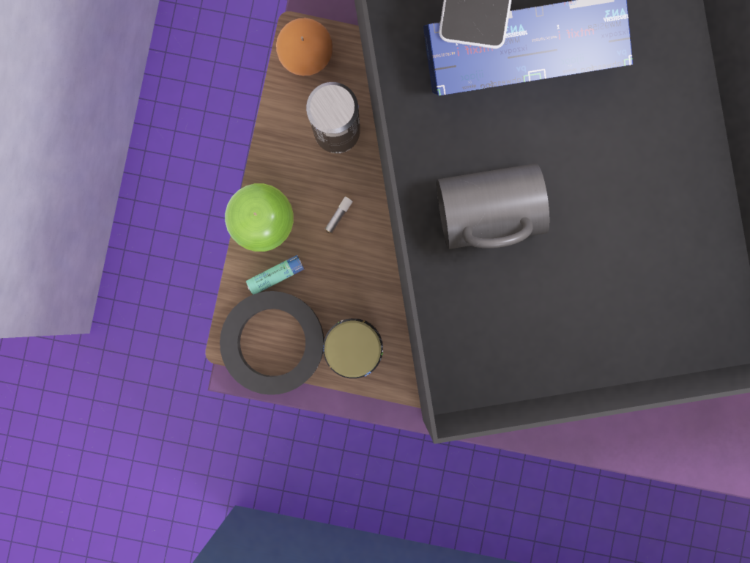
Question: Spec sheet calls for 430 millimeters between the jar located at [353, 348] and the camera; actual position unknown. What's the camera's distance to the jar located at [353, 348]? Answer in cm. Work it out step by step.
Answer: Actual span: about 6.1 cm
Edges: (323, 348), (382, 348)
Apparent span = 382 - 323 = 59 px
Focal length: about 1020 px
Distance from the camera = focal length * actual span / apparent span = 1020 * 6.1 / 59 = 105.5 cm
